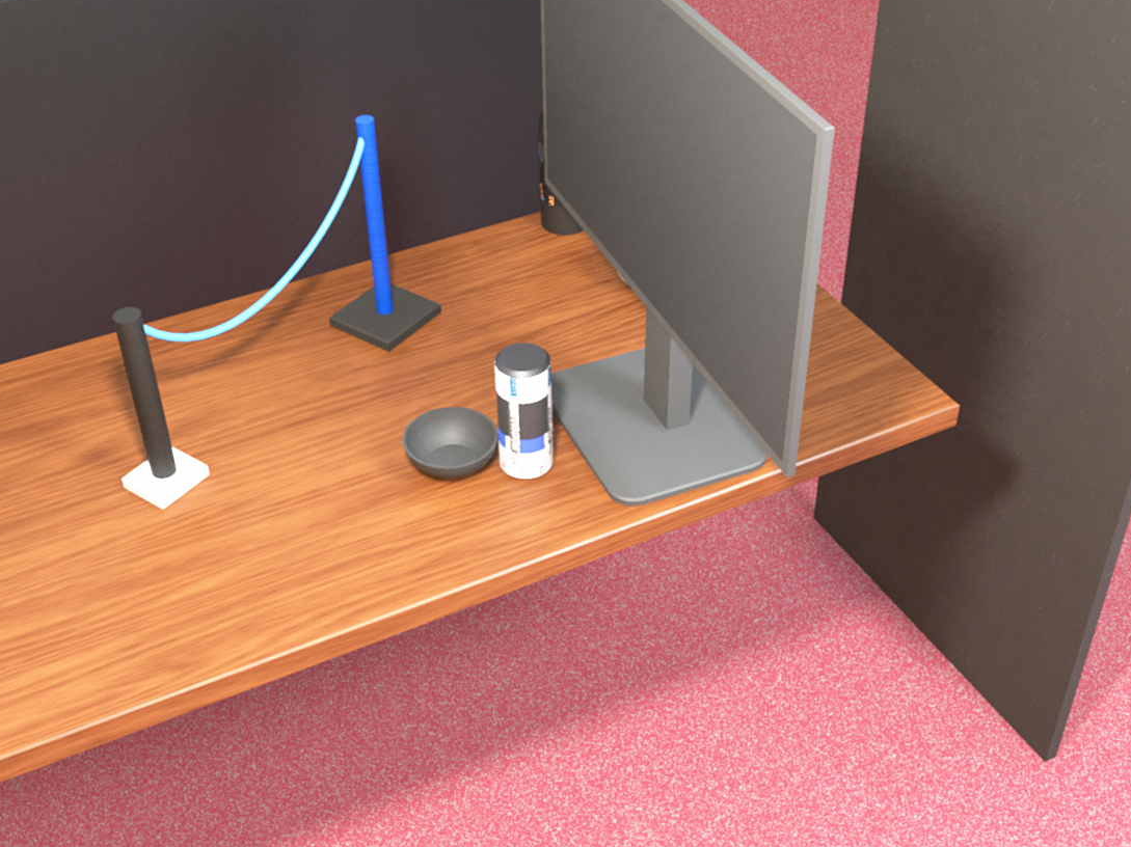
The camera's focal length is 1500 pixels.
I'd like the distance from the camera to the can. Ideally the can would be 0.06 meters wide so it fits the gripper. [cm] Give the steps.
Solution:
Actual size ≈ 5.0 cm
Edge pixels: (497, 411), (550, 410)
Apparent size = √((550 − 497)² + (411 − 410)²) = 53 px
Depth = focal length × actual size / apparent size = 1500 × 5.0 / 53 = 141.5 cm
